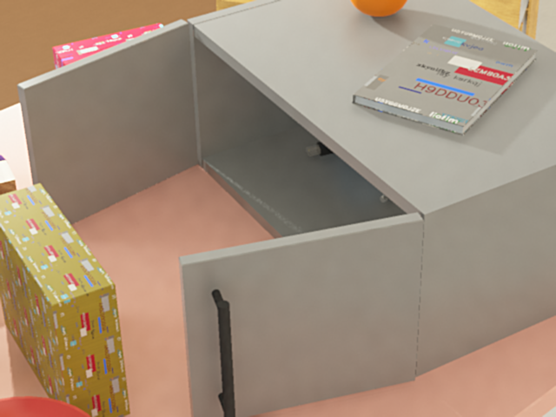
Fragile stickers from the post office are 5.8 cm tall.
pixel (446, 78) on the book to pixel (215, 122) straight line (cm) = 34.6
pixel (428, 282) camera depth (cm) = 124.9
